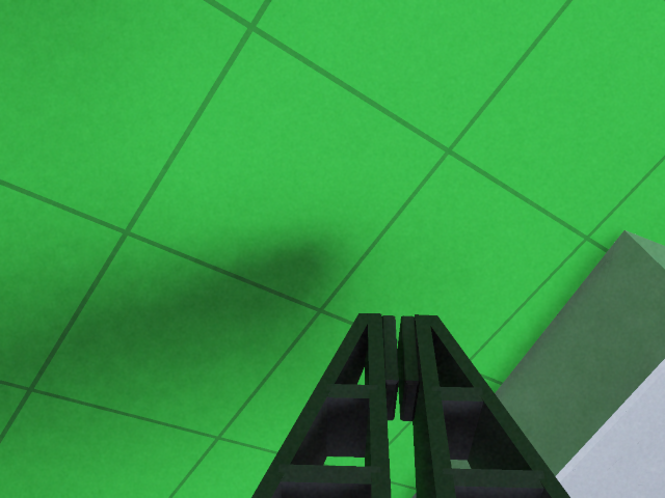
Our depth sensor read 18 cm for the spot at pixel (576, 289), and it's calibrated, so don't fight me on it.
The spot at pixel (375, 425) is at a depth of 9.6 cm.
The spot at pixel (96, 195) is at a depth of 13.4 cm.
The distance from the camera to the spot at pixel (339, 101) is 13.3 cm.
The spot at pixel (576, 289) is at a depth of 18 cm.
